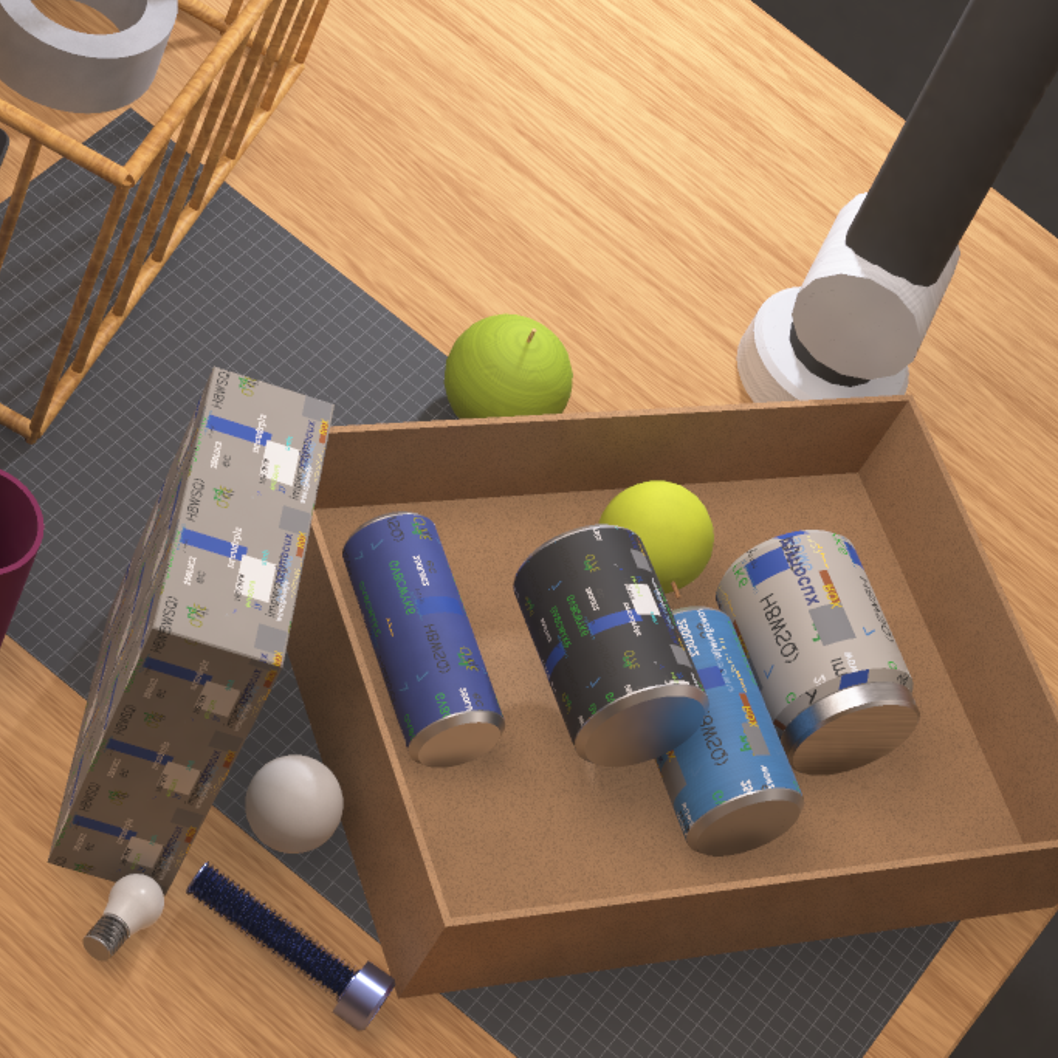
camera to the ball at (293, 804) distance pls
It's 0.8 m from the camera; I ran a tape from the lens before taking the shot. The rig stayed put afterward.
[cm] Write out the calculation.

Depth: about 80.0 cm (given)
So the depth is 80.0 cm.
